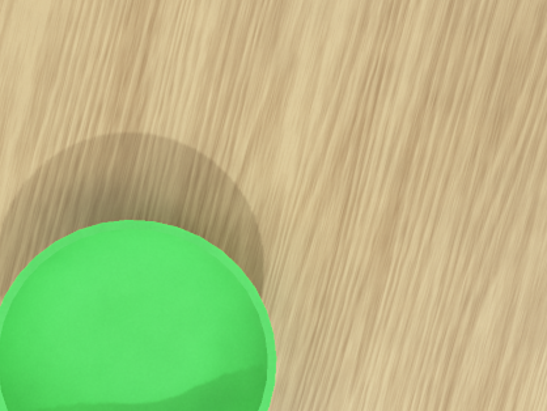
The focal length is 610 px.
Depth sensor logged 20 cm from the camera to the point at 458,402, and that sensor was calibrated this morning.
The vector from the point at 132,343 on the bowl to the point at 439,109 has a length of 12.2 cm.
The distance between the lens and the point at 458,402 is 20 cm.
